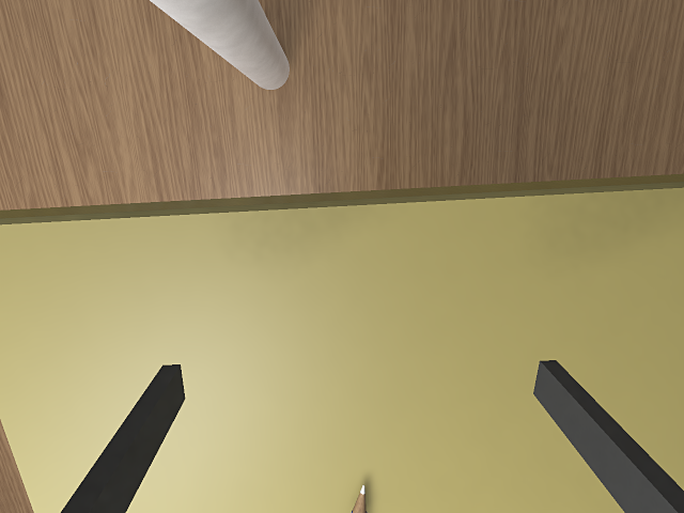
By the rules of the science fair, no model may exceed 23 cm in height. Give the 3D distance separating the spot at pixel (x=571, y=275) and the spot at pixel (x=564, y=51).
97.1 cm.
